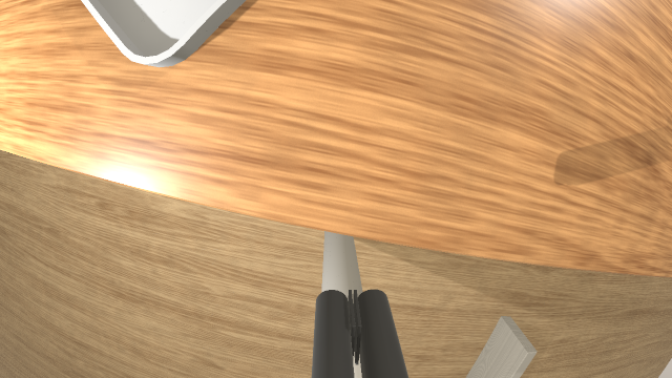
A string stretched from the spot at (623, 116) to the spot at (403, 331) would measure 1273 millimetres.
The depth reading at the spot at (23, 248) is 1151 millimetres.
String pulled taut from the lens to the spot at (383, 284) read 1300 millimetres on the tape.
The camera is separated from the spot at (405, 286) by 1306 millimetres.
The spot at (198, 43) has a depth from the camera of 190 millimetres.
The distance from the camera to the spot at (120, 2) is 178 millimetres.
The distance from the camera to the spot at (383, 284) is 1300 millimetres.
